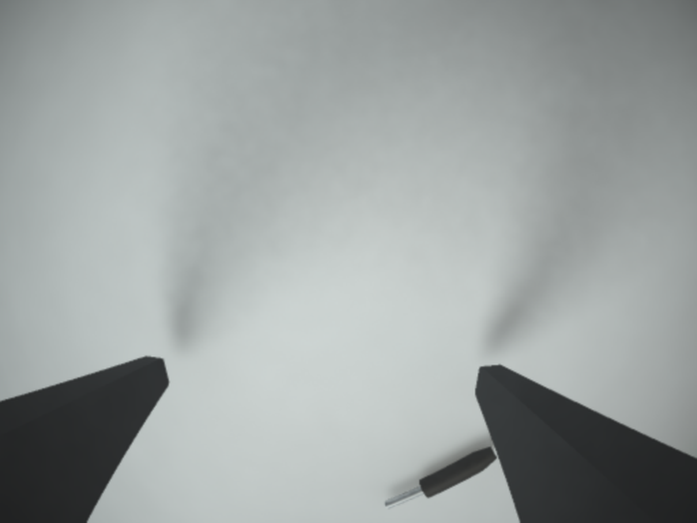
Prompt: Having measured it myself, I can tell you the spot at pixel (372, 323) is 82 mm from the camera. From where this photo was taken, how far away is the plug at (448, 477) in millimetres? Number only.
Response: 84

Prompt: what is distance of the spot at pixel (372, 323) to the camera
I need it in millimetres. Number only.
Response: 82

